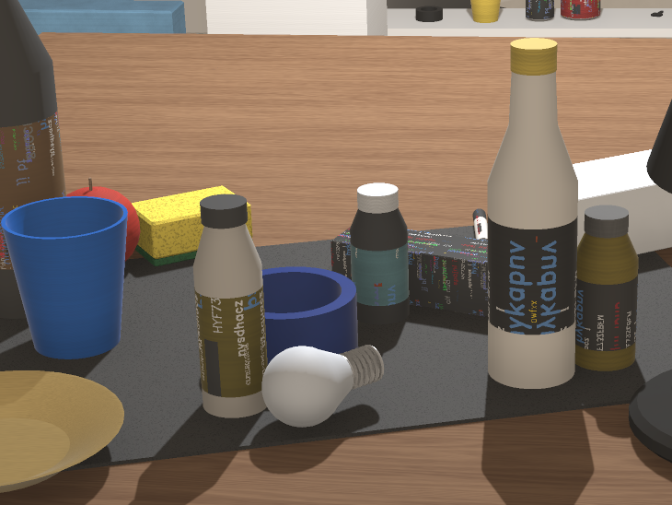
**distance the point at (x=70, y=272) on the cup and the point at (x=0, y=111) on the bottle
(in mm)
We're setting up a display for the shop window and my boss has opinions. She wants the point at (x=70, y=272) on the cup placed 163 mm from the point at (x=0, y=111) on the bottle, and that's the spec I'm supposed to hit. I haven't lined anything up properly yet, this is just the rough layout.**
138 mm

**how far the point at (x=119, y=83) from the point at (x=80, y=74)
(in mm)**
67 mm

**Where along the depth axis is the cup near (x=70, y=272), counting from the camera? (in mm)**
1197 mm

